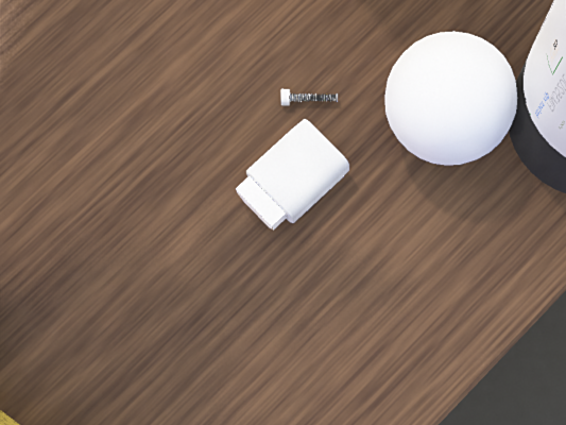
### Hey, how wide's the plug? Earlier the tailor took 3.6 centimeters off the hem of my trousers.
3.1 centimeters

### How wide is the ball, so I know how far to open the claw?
5.5 centimeters

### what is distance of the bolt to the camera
40.8 centimeters

